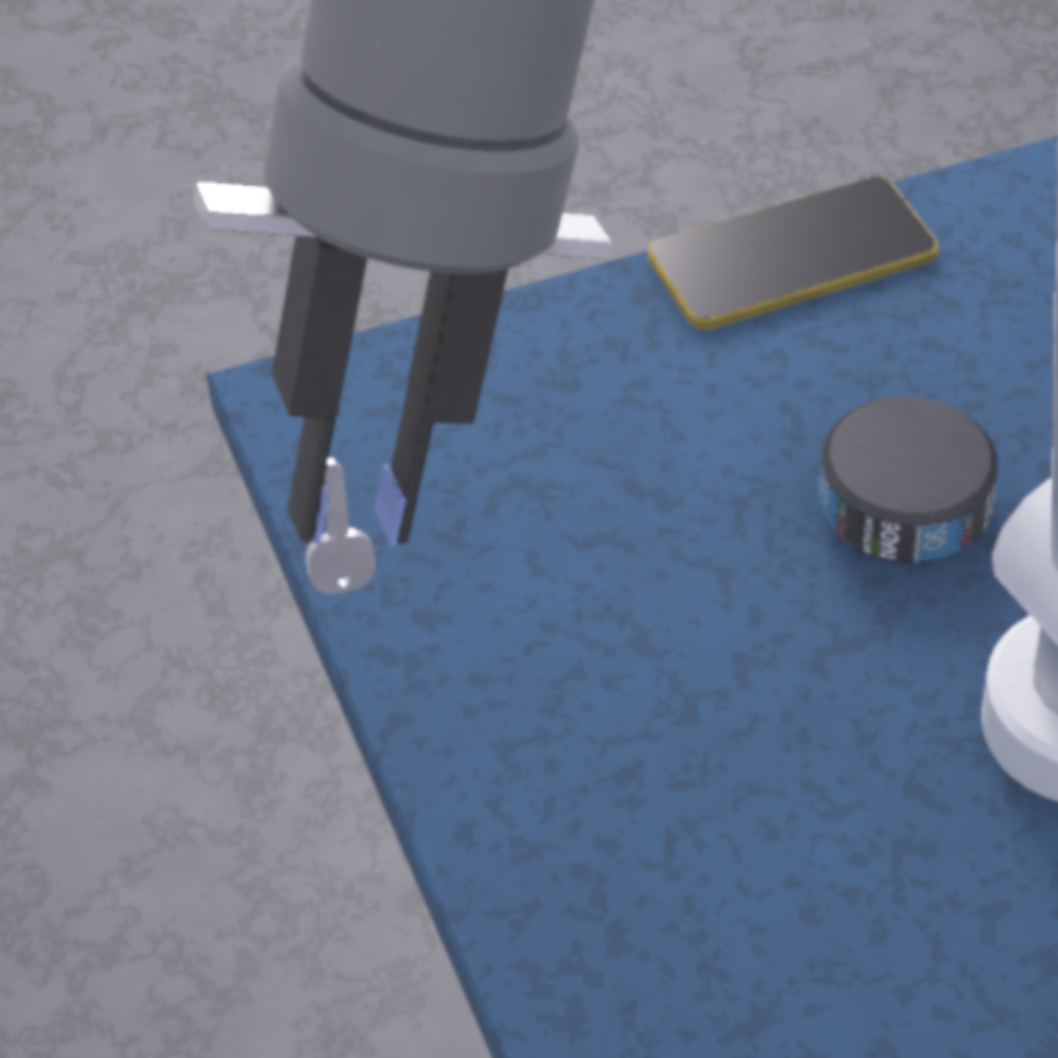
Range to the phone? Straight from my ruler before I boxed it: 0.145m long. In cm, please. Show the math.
Real size = 14.5 cm (given)
Edges: (668, 289), (915, 215)
Size in the image = √((915 - 668)² + (289 - 215)²) = 258 px
Focal length ≈ 2460 px
Distance = focal length · real size / size in the image = 2460 · 14.5 / 258 = 138.3 cm
